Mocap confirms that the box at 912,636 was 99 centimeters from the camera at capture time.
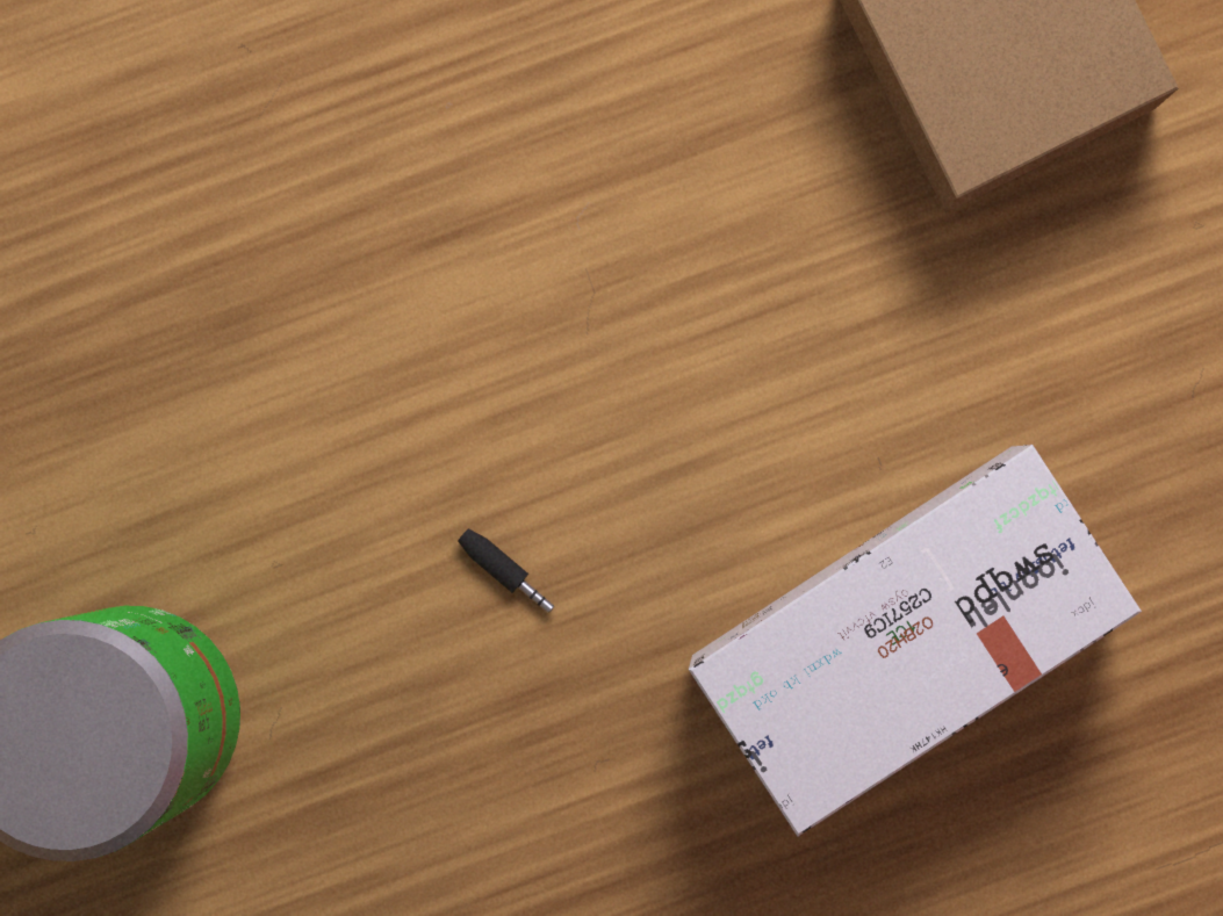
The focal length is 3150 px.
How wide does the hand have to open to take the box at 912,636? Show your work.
Depth = 99.0 cm (from the question)
Opposite edges: (855, 548), (969, 723)
Span in pixels = sqrt((969 - 855)**2 + (723 - 548)**2) = 209 px
Actual span = depth * span in pixels / focal length = 99.0 * 209 / 3150 = 6.6 cm
